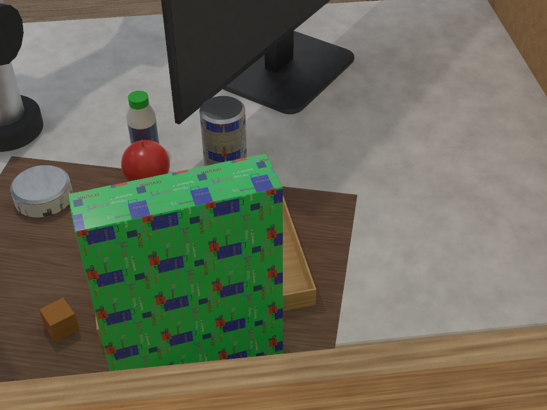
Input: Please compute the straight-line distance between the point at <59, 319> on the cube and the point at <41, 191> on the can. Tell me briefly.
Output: About 24.4 centimetres apart.
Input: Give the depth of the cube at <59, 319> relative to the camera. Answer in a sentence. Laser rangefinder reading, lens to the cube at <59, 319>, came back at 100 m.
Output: That 100 m doesn't fit this picture. I'd estimate 99.9 centimetres.
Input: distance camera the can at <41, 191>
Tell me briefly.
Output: About 116.8 centimetres from the camera.
